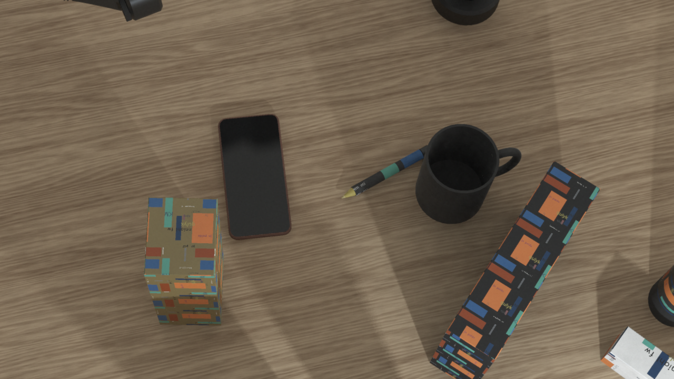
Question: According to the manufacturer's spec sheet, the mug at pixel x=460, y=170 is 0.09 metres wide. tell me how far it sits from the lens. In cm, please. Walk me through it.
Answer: True span = 9.0 cm (as stated)
Endpoints: (428, 145), (487, 194)
Span in pixels = sqrt((487 - 428)**2 + (194 - 145)**2) = 77 px
Focal length ~ 1350 px
Distance = focal length * true span / span in pixels = 1350 * 9.0 / 77 = 157.8 cm
